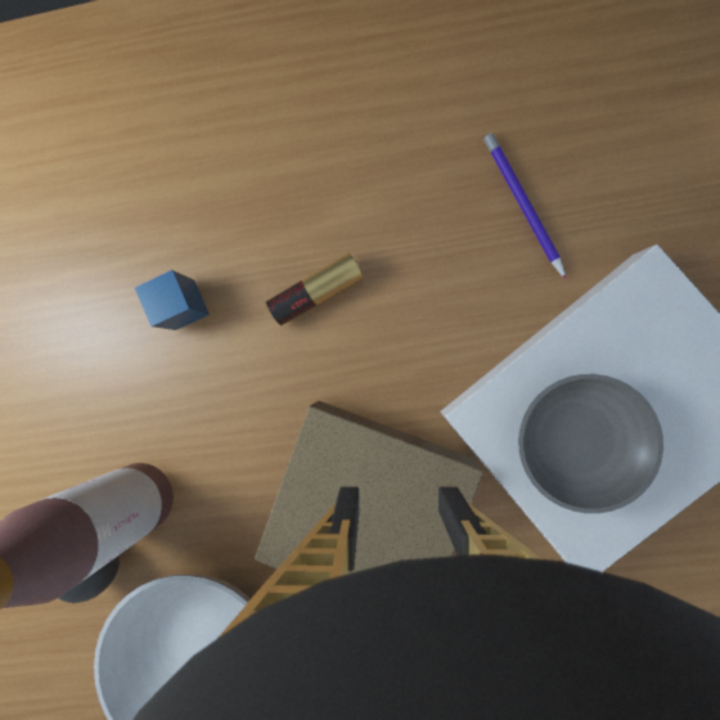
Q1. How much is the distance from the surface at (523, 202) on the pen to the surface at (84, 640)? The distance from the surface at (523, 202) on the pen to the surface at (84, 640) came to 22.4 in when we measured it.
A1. Straight line: 22.4 in.

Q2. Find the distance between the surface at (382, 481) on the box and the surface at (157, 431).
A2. Straight line: 8.5 in.

